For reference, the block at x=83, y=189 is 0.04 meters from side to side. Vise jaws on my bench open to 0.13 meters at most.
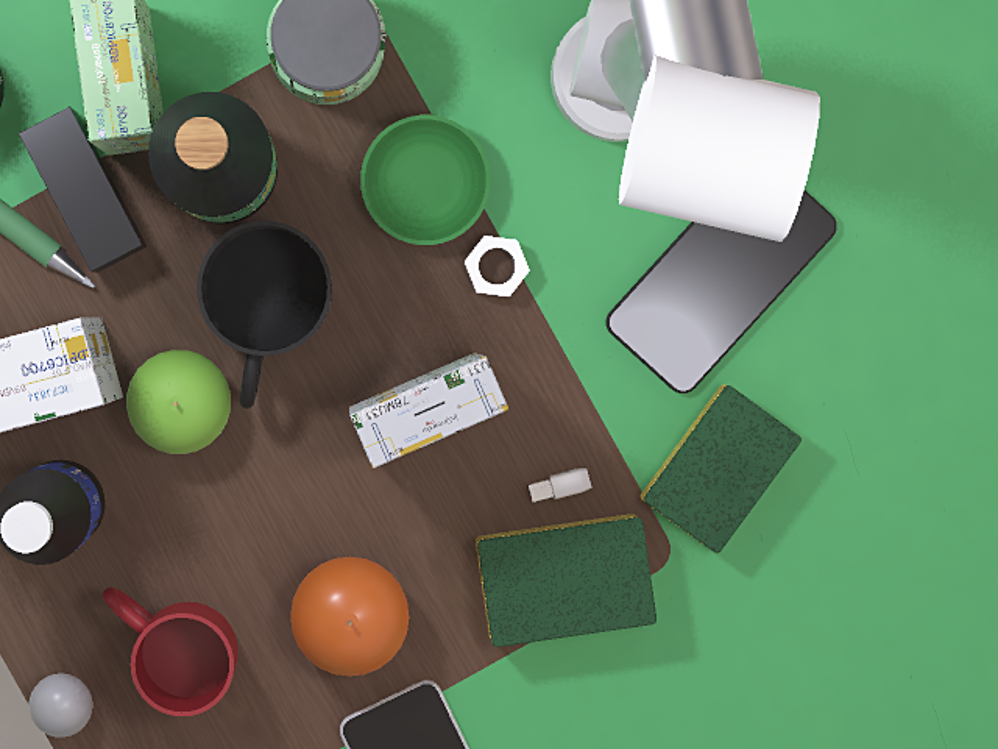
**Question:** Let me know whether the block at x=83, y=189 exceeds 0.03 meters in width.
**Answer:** Yes.

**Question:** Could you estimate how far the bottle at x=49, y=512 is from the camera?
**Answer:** It's 1.76 meters away.

